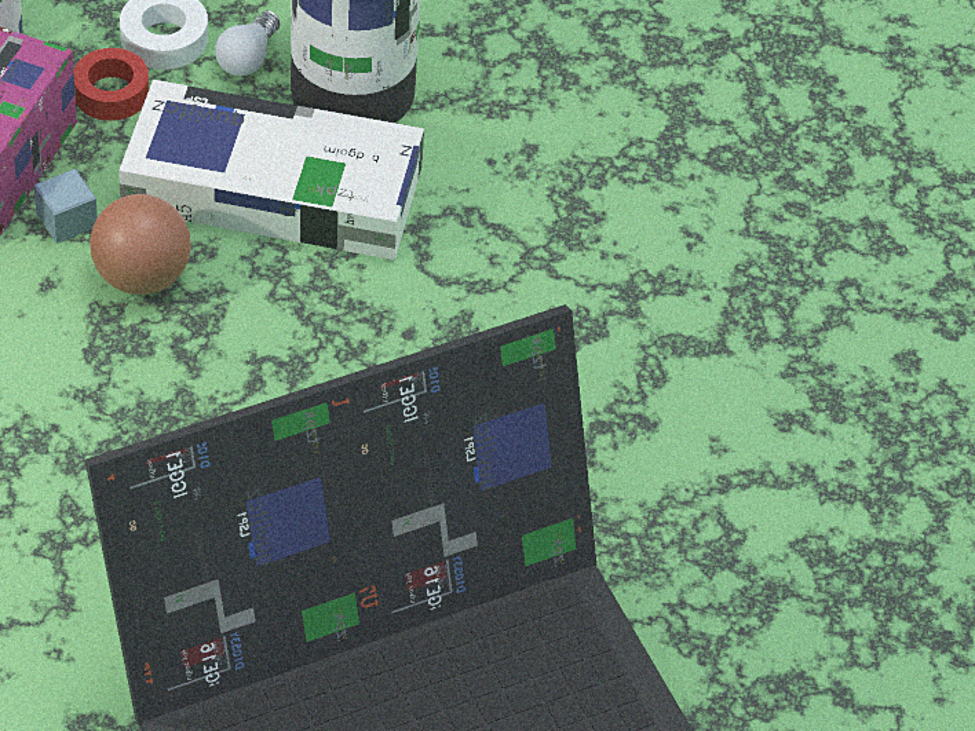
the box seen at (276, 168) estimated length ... 0.2 m
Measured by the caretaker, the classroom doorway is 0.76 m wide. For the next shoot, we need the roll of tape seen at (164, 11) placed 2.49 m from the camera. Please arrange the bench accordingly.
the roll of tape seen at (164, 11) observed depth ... 2.28 m
